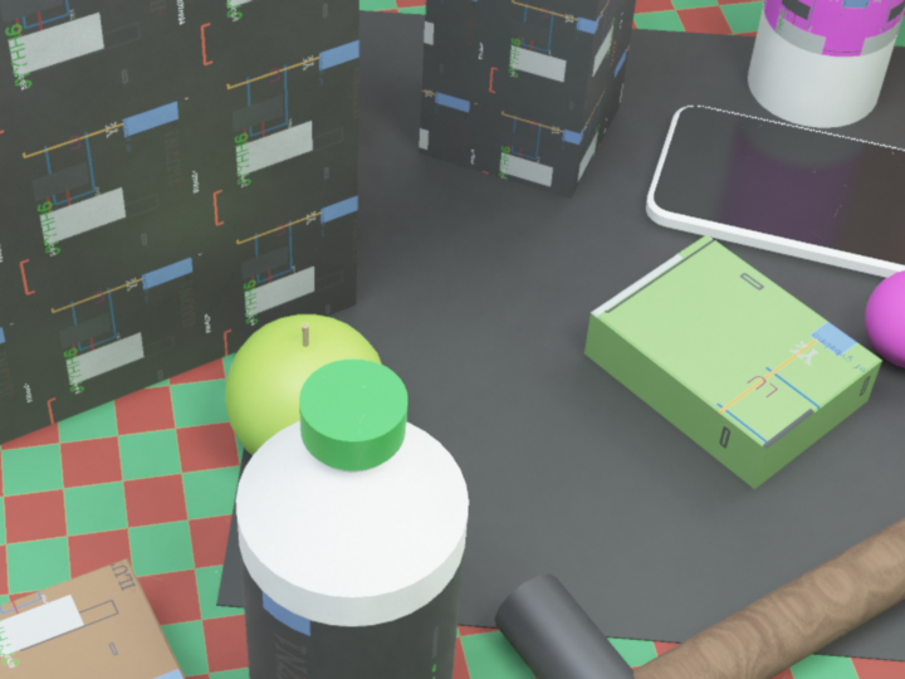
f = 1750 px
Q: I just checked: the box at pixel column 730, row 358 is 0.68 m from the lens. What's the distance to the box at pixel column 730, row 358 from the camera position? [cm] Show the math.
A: Depth ≈ 68.0 cm (your figure)
So the depth is 68.0 cm.
